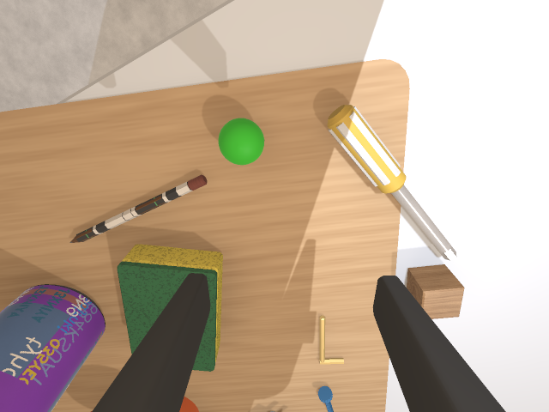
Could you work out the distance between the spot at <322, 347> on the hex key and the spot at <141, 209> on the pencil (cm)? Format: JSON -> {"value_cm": 19.8}
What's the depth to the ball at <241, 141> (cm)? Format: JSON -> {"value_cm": 15.5}
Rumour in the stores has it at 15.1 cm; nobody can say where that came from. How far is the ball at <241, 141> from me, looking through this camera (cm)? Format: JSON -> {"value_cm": 15.5}
